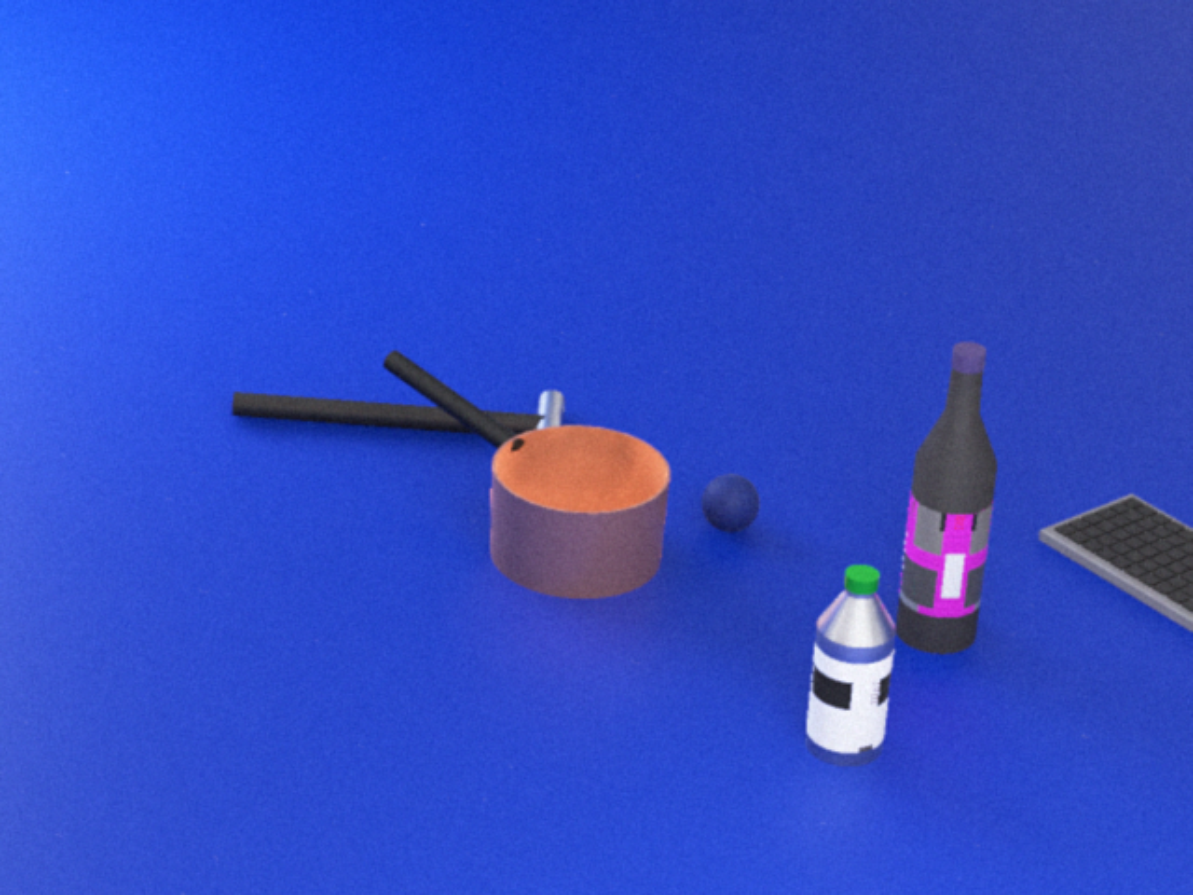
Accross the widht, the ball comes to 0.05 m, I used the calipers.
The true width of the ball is 0.05 m.
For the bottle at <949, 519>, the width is 0.07 m.
